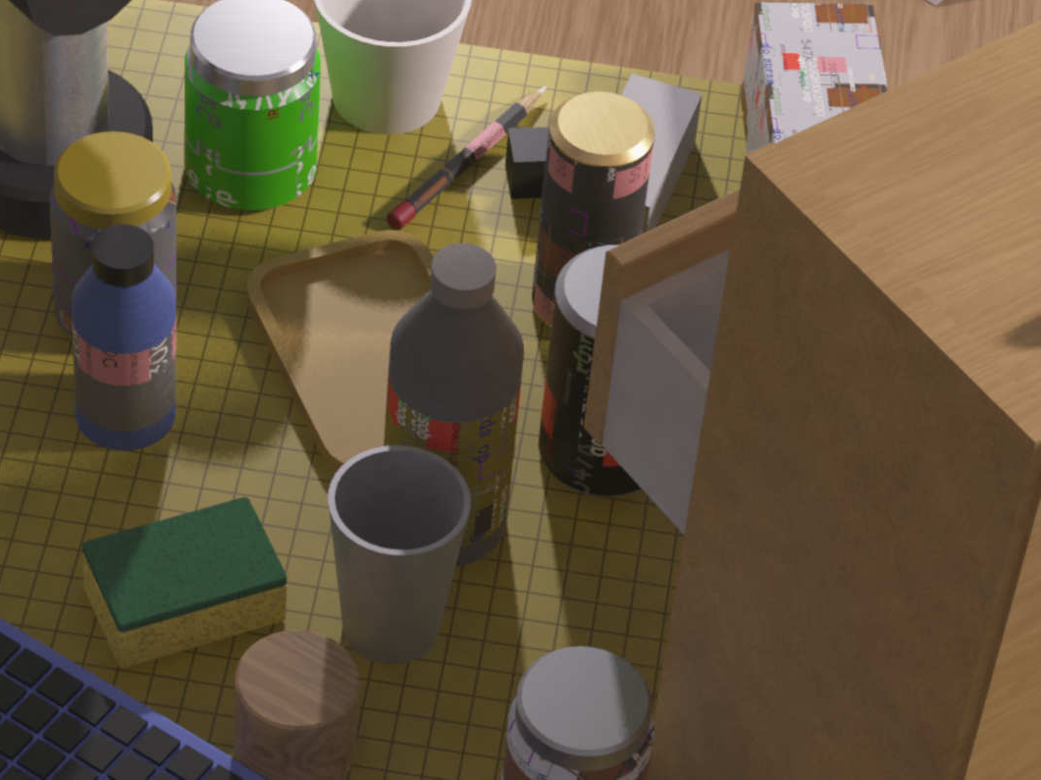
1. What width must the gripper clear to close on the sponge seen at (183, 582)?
In reality, the sponge seen at (183, 582) is 0.06 metres wide.
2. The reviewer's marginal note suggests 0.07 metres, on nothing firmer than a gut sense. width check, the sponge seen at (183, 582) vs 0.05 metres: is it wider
Yes.
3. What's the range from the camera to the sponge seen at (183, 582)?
The distance from the camera to the sponge seen at (183, 582) is 1.75 metres.
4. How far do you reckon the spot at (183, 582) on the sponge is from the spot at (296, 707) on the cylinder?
Measured point to point, the spot at (183, 582) on the sponge and the spot at (296, 707) on the cylinder are 0.11 metres apart.
